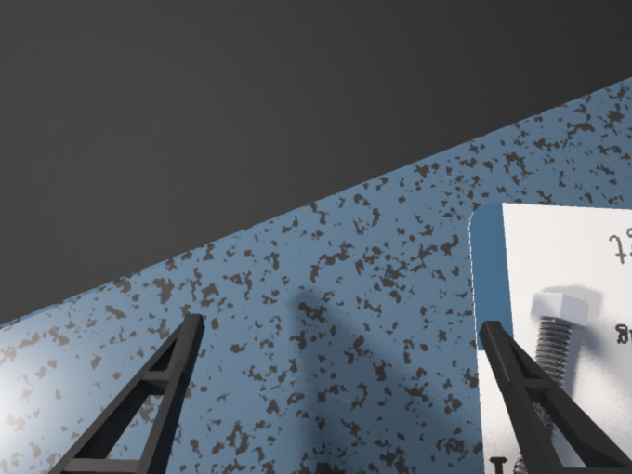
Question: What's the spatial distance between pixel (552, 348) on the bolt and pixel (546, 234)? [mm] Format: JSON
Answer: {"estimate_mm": 51}

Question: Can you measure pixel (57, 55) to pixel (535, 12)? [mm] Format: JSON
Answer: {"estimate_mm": 1405}

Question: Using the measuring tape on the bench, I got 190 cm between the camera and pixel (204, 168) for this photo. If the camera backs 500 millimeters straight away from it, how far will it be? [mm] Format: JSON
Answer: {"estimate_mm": 2400}

